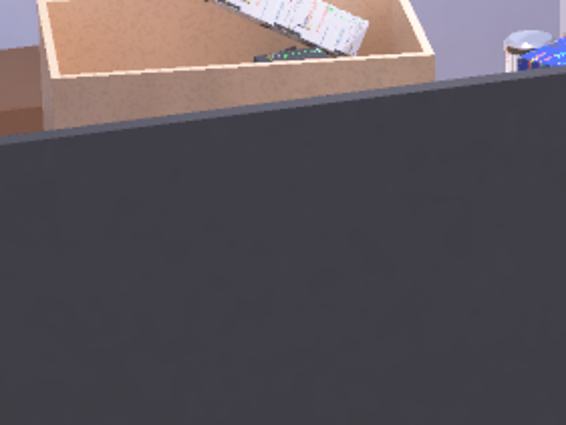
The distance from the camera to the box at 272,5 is 4 meters.
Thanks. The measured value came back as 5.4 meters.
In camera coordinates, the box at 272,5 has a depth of 5.4 meters.
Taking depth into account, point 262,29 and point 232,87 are 0.3 meters apart.
